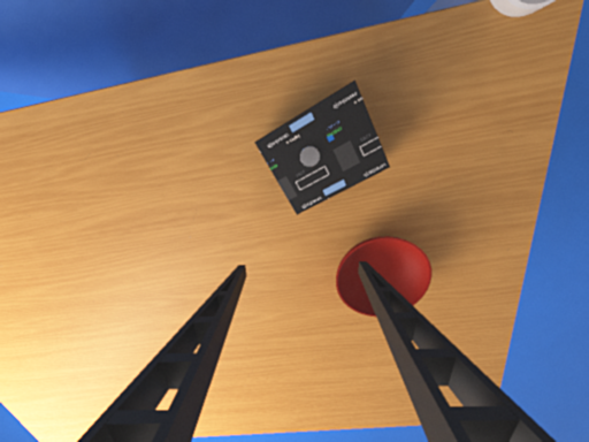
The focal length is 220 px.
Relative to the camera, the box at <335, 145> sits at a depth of 27.7 cm.
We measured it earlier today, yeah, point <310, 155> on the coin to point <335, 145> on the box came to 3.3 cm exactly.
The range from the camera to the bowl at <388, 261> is 37.8 cm.
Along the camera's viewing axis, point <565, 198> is 93.7 cm out.
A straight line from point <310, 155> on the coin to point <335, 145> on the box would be 3.3 cm long.
